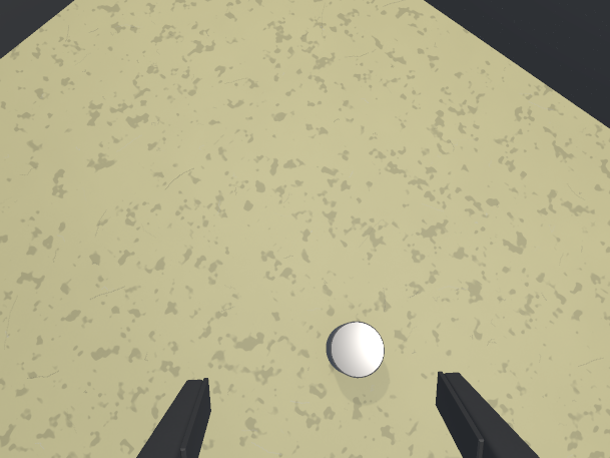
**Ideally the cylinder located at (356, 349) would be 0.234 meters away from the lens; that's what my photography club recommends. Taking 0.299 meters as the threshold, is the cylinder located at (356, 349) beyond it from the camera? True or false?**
False.

